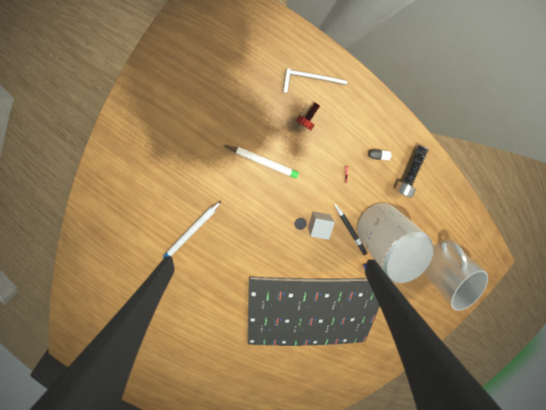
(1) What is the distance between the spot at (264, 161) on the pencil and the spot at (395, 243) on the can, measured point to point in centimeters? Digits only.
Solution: 19.4
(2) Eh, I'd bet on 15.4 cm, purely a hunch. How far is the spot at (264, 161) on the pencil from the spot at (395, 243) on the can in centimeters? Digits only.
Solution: 19.4
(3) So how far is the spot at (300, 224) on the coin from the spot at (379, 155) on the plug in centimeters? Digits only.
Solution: 15.1
